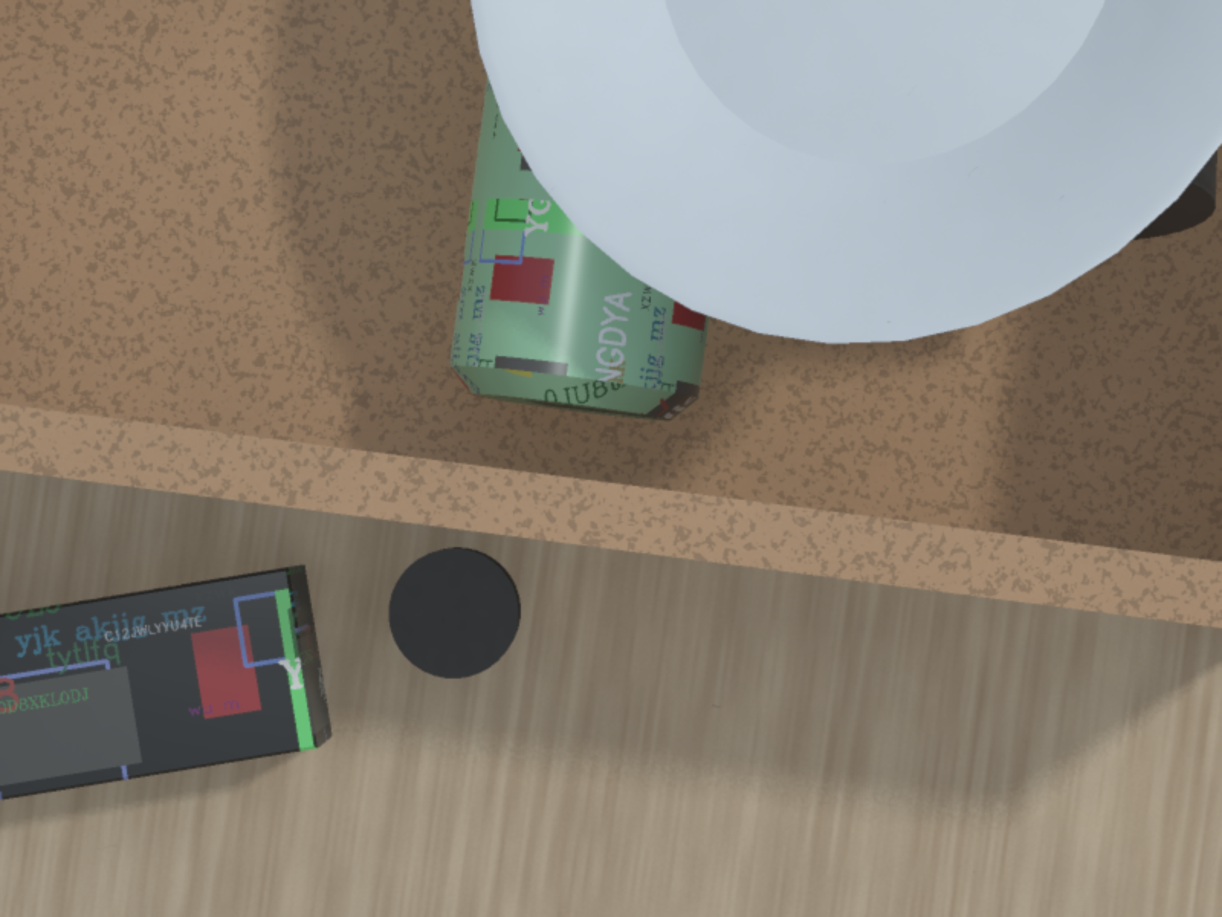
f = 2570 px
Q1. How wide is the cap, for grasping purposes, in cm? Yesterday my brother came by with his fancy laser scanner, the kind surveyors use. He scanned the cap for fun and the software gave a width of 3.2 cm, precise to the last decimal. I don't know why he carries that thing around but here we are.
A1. 3.2

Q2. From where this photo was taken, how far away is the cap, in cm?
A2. 62.8

